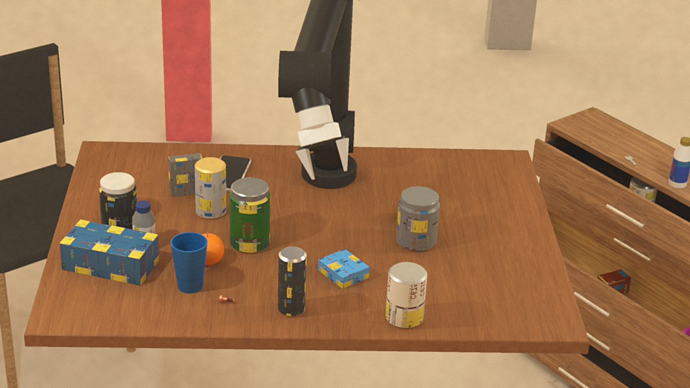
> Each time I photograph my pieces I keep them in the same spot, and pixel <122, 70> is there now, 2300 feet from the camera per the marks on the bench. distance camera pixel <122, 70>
I think there's been a mix-up: it looks like 18 feet, not 2300 feet.
